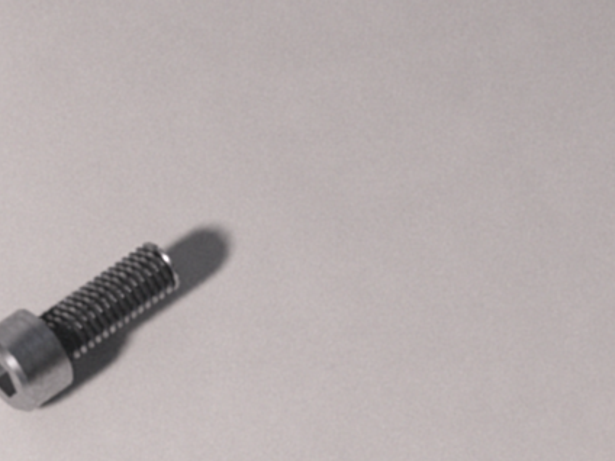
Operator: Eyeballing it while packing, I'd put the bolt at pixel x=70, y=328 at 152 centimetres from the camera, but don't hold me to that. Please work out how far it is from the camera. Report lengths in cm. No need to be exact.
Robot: 46 centimetres.
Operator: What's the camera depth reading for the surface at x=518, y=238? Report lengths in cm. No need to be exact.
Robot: 49 centimetres.
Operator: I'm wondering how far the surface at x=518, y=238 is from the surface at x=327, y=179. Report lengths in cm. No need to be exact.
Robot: 3 centimetres.
